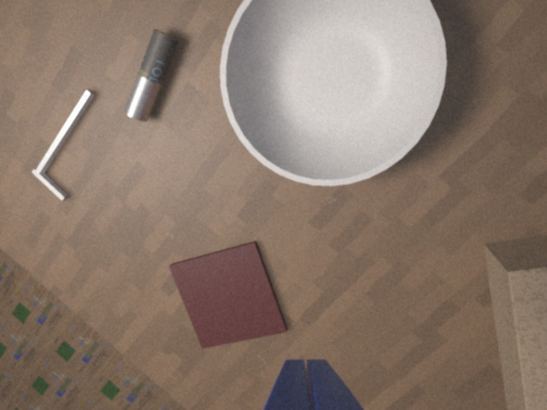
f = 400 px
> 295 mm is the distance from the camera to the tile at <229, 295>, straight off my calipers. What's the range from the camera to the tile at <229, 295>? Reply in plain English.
295 mm from the camera.
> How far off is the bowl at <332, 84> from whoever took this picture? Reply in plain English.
244 mm.
